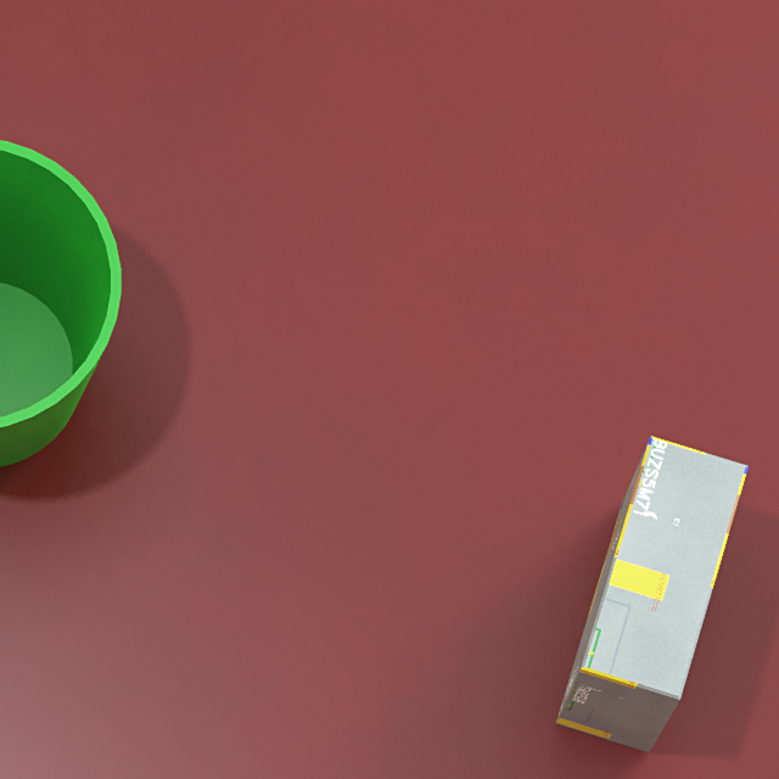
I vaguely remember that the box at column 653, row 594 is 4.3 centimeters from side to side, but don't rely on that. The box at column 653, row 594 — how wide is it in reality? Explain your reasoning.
Depth ≈ 114.1 cm
Opposite edges: (599, 579), (705, 610)
Size in pixels = √((705 − 599)² + (610 − 579)²) = 110 px
Focal length ≈ 3990 px
Real size = depth × size in pixels ÷ focal length = 114.1 × 110 ÷ 3990 = 3.1 cm
